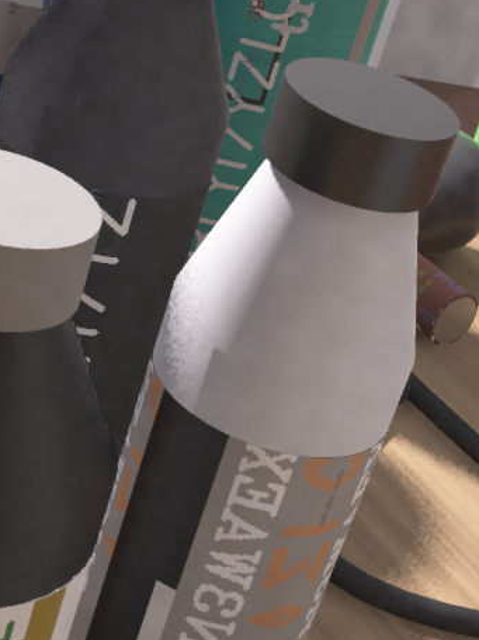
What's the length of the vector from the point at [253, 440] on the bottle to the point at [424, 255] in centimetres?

30.2 cm

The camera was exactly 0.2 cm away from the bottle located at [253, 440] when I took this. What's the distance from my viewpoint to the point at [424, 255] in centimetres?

58.9 cm

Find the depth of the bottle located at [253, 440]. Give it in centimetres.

It looks closer to 29.6 cm, so I'd double-check that 0.2 cm.

